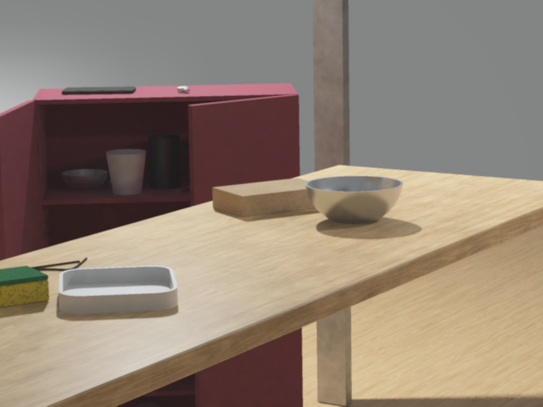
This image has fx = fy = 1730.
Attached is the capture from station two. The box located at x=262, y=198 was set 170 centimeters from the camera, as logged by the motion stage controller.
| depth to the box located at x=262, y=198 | 170 centimeters |
